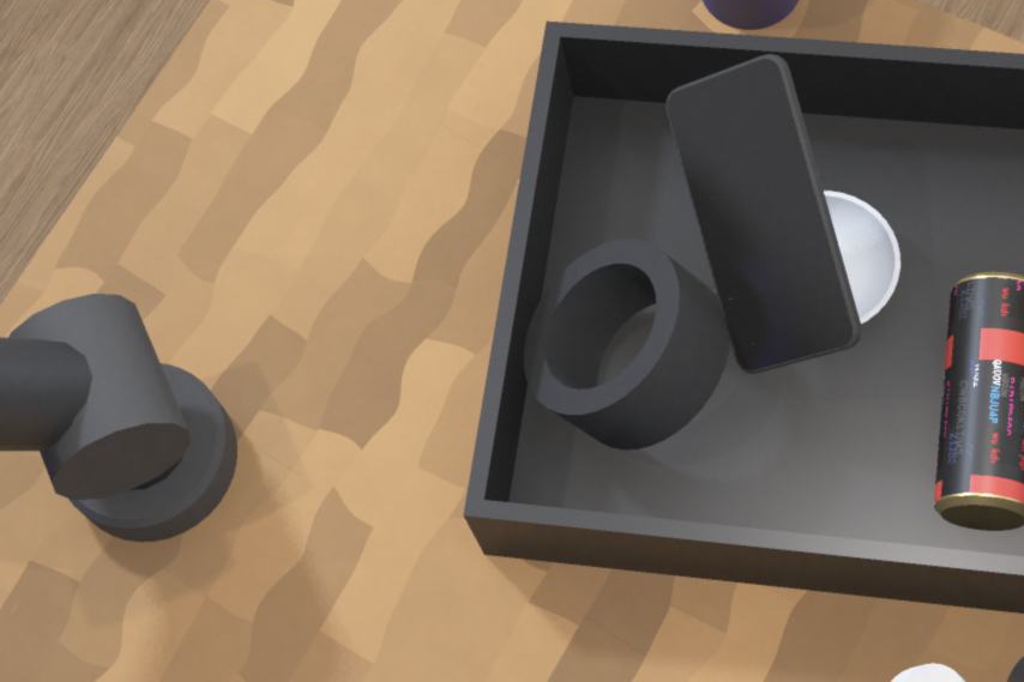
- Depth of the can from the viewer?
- About 110.3 cm.
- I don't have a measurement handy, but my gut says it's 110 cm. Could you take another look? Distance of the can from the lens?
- Approximately 110.3 cm.
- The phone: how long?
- That's around 16.1 cm.
